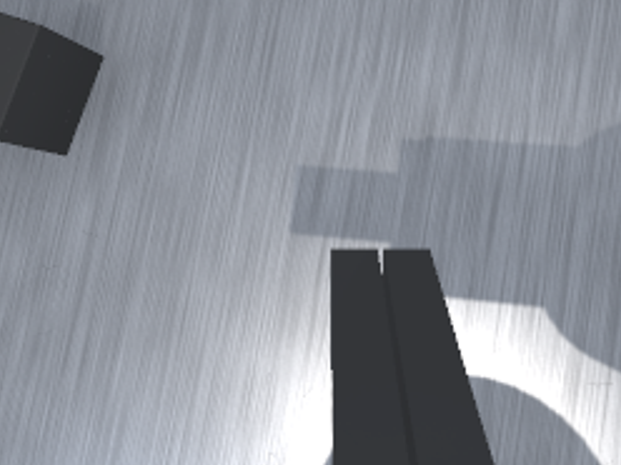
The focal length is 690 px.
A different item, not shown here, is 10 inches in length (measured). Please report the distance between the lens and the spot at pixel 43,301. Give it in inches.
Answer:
9.1 inches
